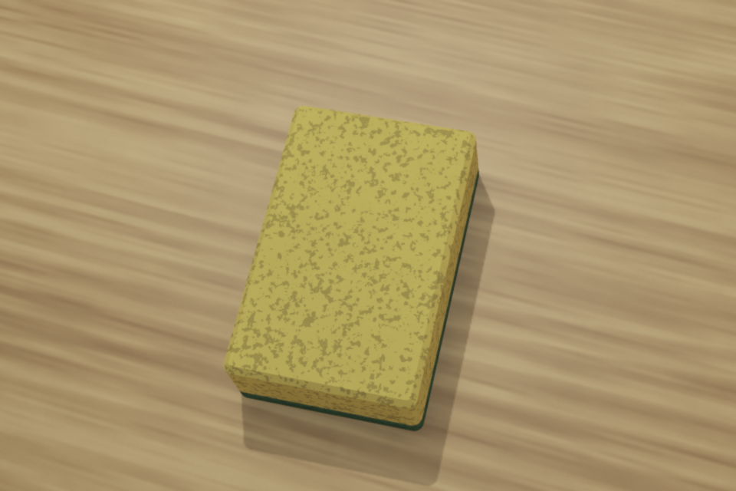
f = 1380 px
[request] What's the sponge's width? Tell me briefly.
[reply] In reality, the sponge is 6.7 cm wide.
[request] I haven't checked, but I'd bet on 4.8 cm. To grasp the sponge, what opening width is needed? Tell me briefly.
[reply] The sponge measures 6.7 cm across.
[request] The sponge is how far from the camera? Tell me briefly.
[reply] Measured from the camera, the sponge is 44.6 cm away.
